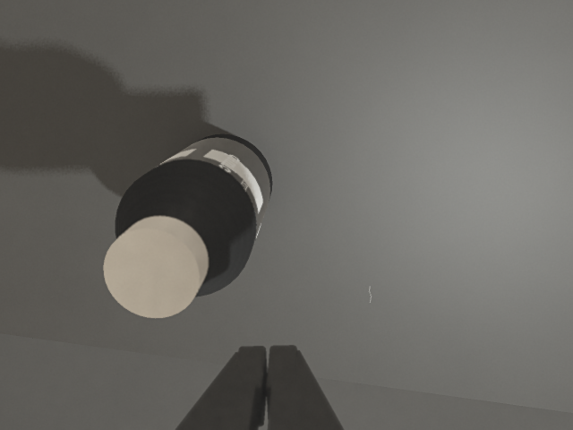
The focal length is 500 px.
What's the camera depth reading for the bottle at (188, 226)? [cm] 16.2
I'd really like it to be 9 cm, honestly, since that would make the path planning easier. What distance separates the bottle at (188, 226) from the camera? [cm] 16.2
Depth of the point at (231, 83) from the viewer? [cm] 26.1
